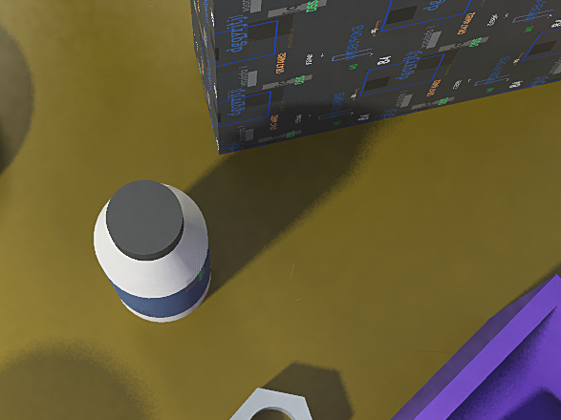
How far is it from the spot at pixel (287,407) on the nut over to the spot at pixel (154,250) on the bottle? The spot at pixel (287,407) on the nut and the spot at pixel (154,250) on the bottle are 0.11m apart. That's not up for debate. 0.11m
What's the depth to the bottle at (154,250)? About 0.387m
